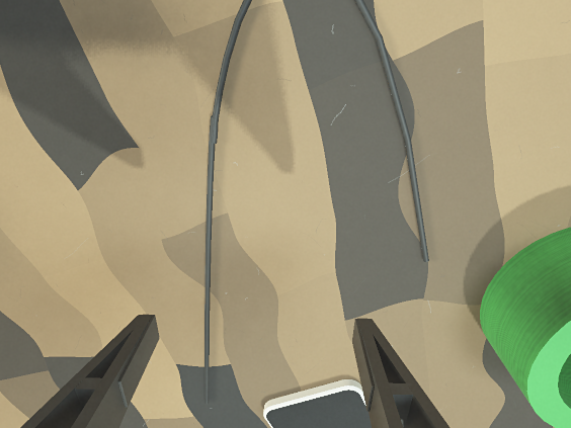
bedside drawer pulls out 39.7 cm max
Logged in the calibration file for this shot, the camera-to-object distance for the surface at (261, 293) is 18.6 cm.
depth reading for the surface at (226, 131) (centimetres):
14.9
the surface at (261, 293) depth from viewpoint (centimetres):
18.6
